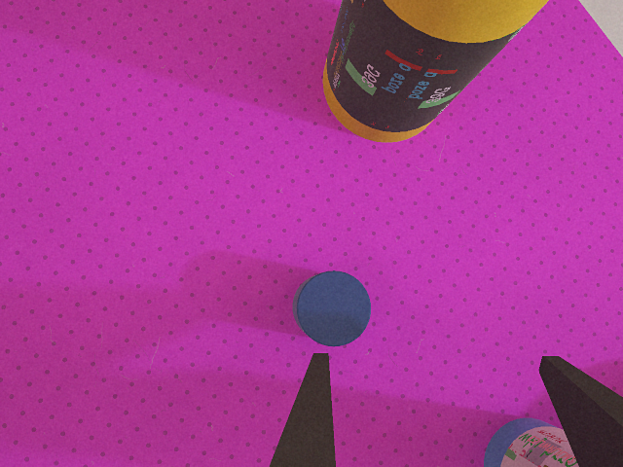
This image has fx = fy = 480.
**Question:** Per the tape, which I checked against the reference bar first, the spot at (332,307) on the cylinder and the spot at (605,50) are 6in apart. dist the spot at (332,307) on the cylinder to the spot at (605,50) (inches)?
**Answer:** 6in

